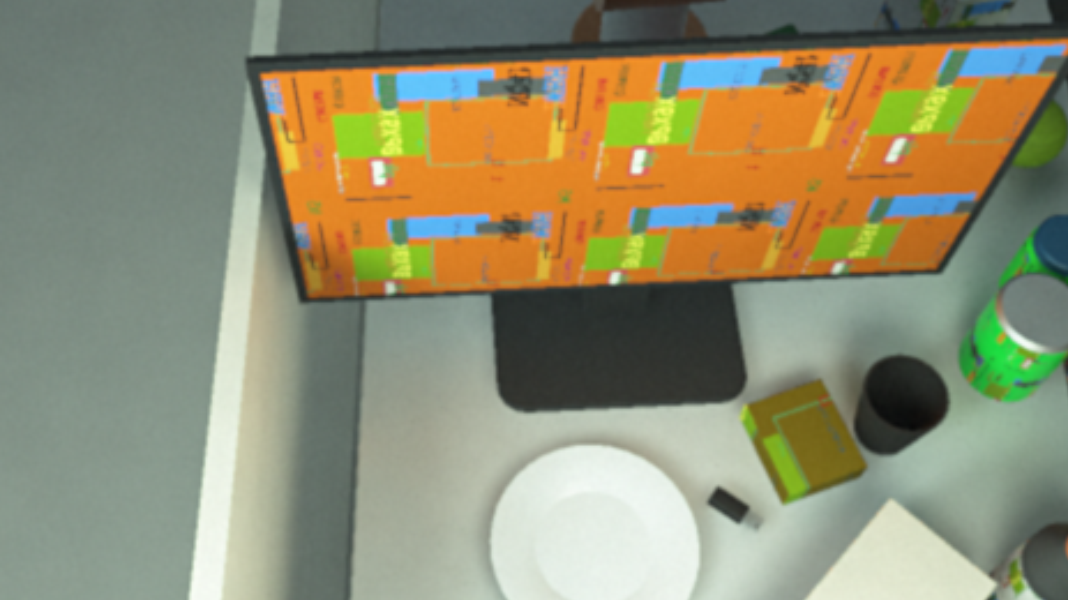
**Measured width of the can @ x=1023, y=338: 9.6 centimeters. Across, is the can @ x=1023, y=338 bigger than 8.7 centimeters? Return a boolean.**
True

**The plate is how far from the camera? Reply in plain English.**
The camera is 152.3 centimeters from the plate.

